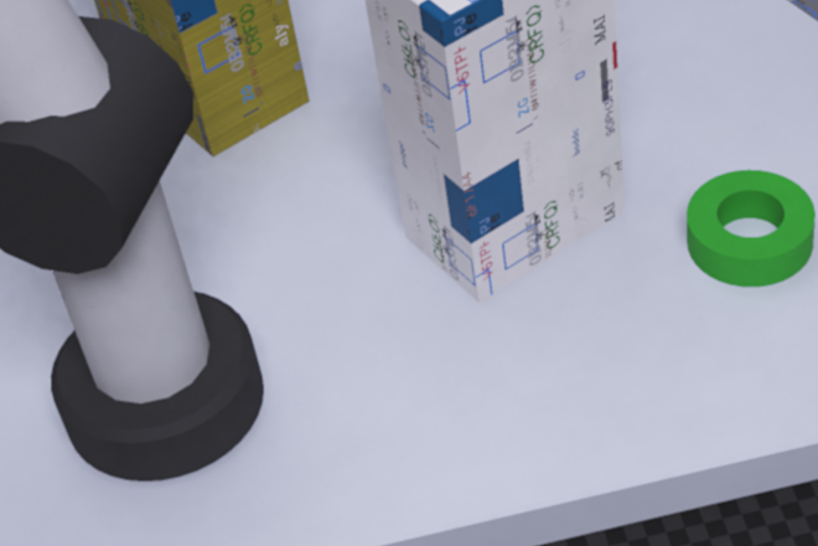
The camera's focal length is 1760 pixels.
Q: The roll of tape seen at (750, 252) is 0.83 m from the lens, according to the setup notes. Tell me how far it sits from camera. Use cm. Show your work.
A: Distance = 83.0 cm (from the question)
There's nothing to calculate: the depth is 83.0 cm.
